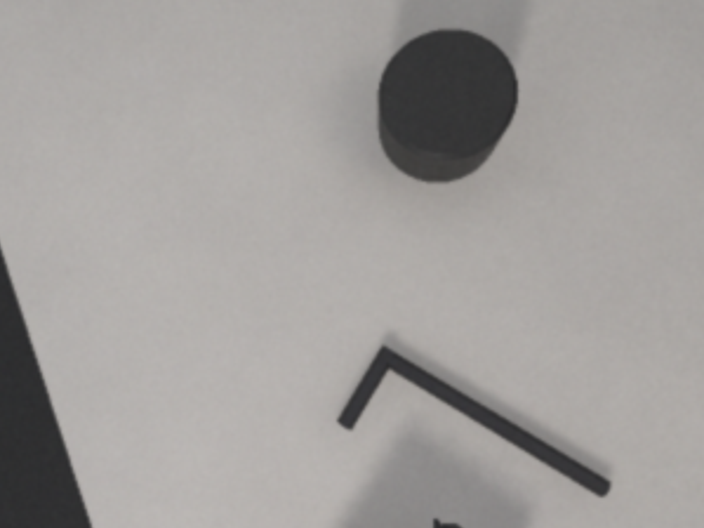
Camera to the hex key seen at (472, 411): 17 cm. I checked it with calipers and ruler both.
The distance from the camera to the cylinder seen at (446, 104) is 15.4 cm.
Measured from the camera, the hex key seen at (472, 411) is 17 cm away.
